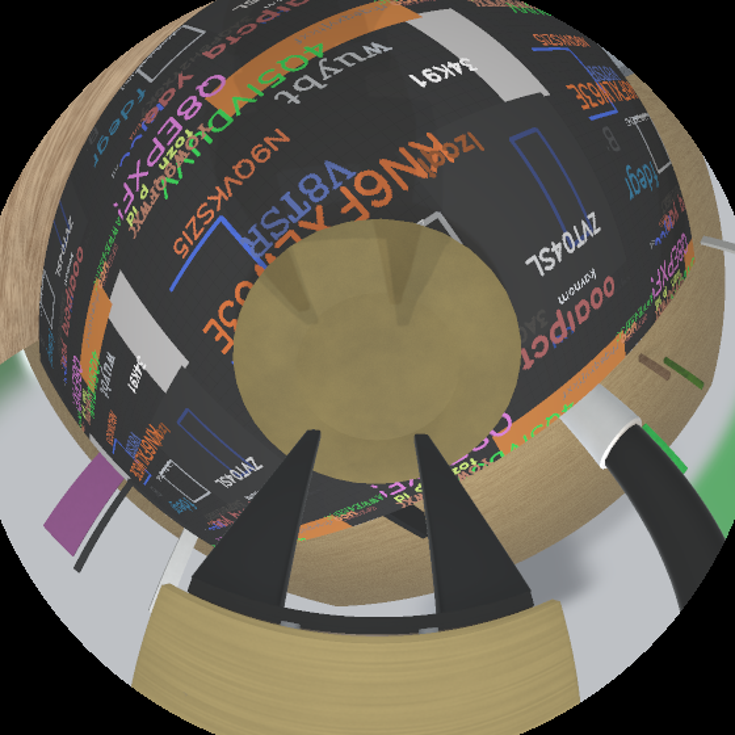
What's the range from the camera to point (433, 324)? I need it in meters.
0.152 m.
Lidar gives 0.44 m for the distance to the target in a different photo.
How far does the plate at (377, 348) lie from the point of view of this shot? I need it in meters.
0.16 m.
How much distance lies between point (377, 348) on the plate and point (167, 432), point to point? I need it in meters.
0.253 m.
